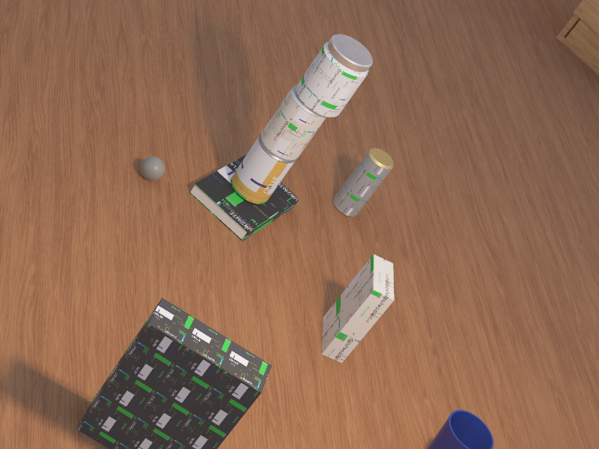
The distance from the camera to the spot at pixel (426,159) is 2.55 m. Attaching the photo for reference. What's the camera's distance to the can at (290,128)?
The camera is 2 m from the can at (290,128).
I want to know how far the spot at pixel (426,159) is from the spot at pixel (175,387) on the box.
1.13 m
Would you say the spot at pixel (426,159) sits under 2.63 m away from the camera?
yes
